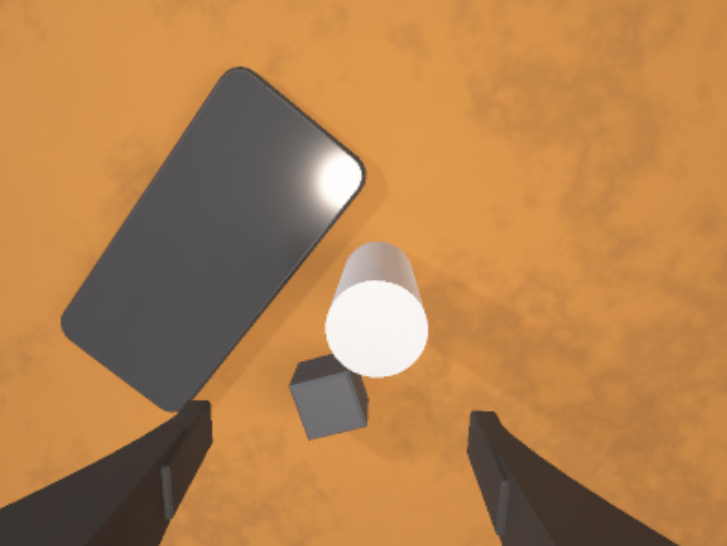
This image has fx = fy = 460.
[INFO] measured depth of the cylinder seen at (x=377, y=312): 137 millimeters
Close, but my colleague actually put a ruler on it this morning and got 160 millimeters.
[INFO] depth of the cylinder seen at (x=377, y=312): 160 millimeters
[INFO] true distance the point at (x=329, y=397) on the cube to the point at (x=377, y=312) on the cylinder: 82 millimeters
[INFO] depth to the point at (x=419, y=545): 277 millimeters
